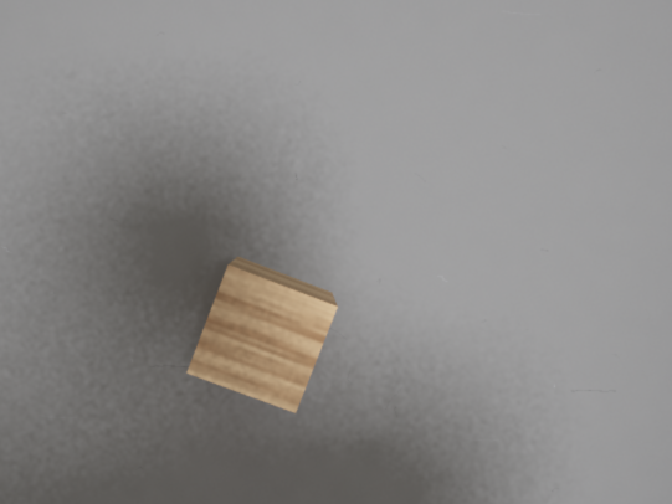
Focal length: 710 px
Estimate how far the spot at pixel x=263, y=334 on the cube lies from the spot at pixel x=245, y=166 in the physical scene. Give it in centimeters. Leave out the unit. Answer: 5.4
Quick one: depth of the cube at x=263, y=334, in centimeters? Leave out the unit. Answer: 18.3
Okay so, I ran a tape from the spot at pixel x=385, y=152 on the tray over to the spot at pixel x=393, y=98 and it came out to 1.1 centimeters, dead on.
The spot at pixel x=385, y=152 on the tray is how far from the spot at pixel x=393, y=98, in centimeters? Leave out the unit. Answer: 1.1
